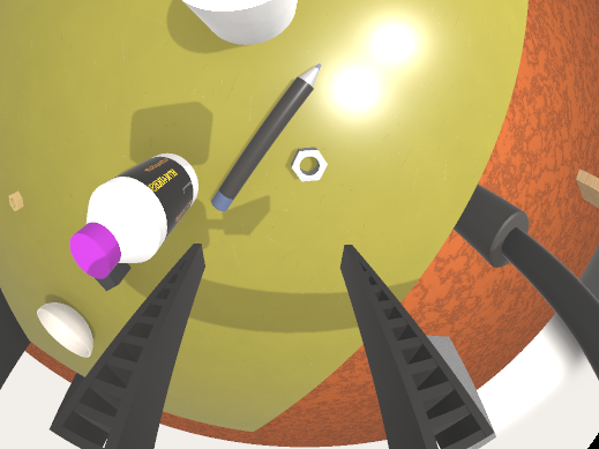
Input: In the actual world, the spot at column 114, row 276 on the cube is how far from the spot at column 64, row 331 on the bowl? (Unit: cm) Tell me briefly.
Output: About 30.5 cm.
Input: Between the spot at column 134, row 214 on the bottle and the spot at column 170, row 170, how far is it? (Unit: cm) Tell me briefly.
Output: Looks like 5.9 cm.
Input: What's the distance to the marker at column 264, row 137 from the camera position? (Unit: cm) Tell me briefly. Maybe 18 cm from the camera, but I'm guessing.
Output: Around 17.6 cm.
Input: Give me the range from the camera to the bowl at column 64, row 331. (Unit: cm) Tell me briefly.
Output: That's 28.1 cm.
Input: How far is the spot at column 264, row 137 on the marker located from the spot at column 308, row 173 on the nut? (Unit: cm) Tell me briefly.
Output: It comes to 4.8 cm.
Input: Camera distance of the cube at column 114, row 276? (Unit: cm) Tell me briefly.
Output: Its depth is about 21.3 cm.
